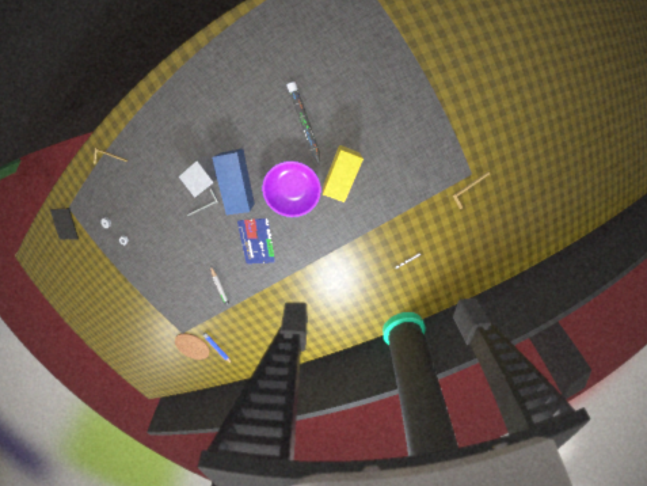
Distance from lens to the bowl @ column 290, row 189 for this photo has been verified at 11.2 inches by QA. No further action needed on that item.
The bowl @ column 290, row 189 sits 11.2 inches from the camera.
